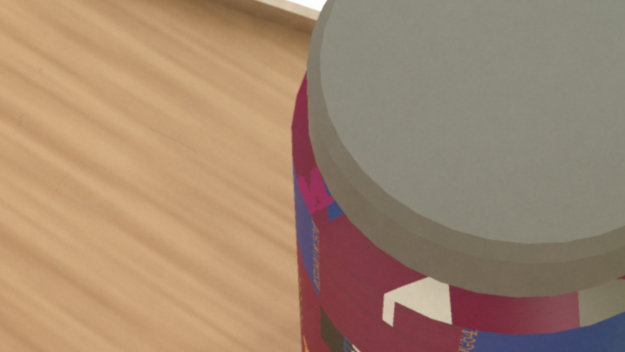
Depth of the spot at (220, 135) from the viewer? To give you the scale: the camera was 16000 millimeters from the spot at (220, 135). That 16000 millimeters doesn't fit this picture. I'd estimate 380 millimeters.
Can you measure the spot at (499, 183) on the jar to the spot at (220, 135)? 189 millimeters
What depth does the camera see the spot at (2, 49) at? 395 millimeters
